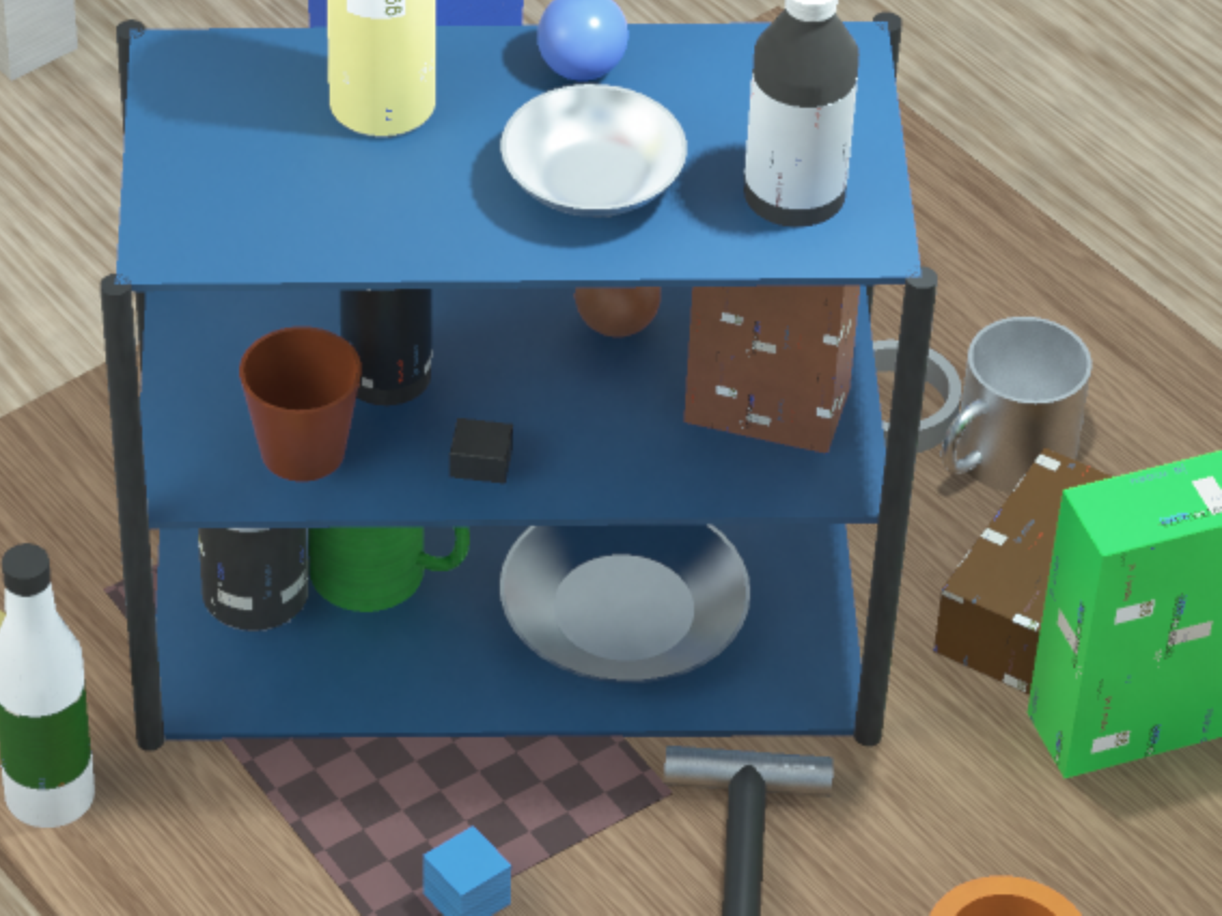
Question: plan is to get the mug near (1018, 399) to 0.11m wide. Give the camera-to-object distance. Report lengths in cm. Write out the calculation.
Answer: Actual size ≈ 8.4 cm
Edge pixels: (964, 388), (1081, 421)
Size in pixels = sqrt((1081 - 964)^2 + (421 - 388)^2) = 122 px
Focal length ≈ 4140 px
Distance from the camera = focal length * actual size / size in pixels = 4140 * 8.4 / 122 = 285.0 cm
